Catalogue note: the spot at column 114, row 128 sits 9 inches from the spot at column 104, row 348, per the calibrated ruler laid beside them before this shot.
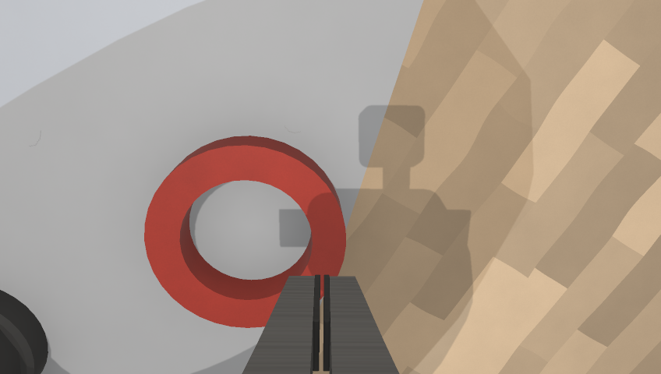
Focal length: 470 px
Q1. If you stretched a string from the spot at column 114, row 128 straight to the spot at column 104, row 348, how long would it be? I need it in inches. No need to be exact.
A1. 9

